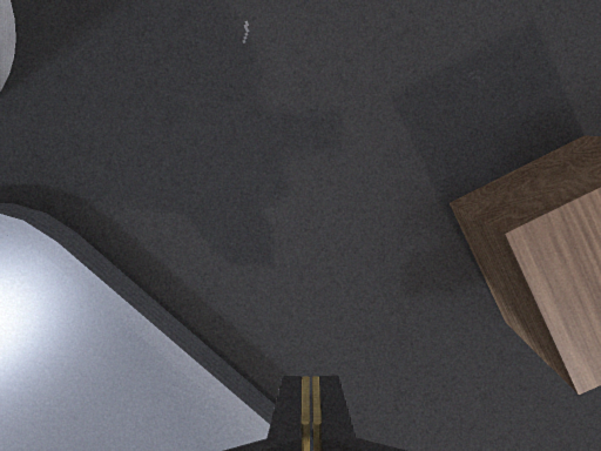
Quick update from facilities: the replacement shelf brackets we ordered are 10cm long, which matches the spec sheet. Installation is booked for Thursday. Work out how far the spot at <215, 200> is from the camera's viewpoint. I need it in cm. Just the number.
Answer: 15.3
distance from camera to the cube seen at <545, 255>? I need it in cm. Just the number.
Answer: 11
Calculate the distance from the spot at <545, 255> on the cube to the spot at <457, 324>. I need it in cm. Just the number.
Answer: 5.7
